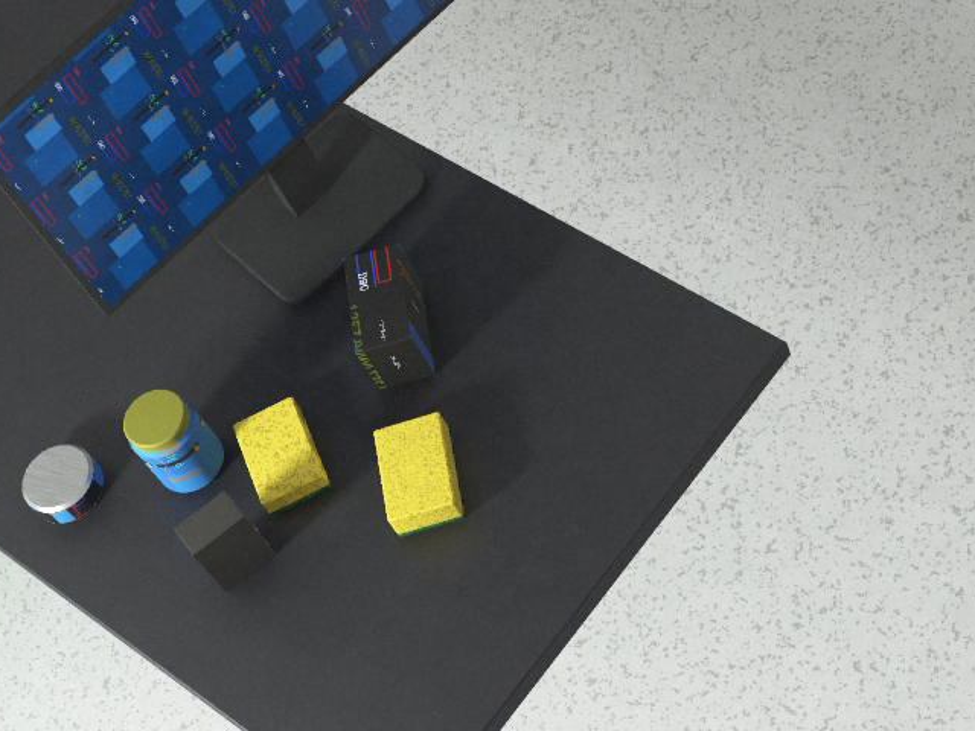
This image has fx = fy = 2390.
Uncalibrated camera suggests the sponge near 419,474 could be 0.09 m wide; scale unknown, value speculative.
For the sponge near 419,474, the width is 0.08 m.
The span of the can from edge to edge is 0.08 m.
